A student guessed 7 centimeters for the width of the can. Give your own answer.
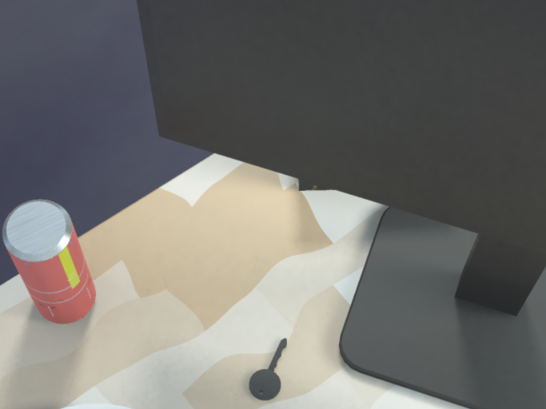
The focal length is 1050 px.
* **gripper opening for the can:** 5 centimeters
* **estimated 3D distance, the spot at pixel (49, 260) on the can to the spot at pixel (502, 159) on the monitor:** 34 centimeters
